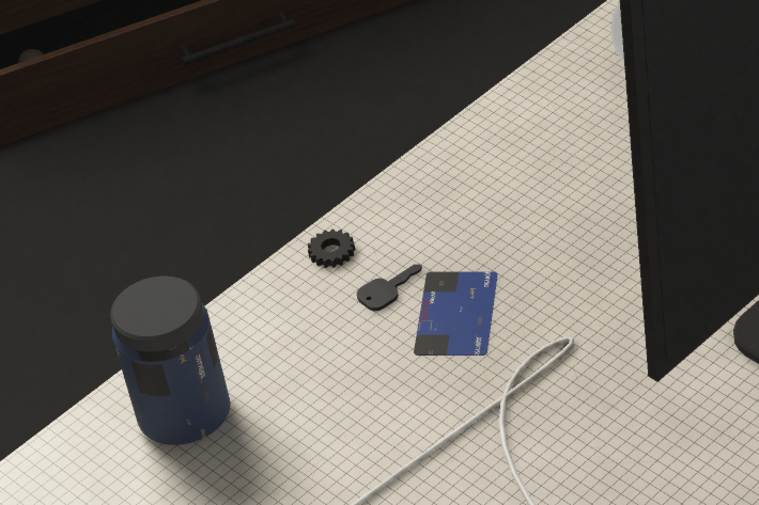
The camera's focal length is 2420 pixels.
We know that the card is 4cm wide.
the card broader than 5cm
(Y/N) N.
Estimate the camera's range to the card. The depth is 132cm.
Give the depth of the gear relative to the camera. It's 136cm away.
